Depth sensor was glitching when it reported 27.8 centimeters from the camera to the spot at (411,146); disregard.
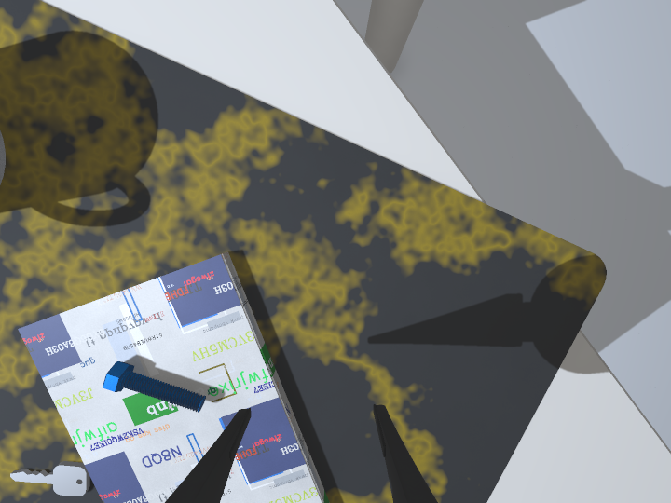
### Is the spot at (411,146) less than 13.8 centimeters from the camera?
no

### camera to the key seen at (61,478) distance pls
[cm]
22.7

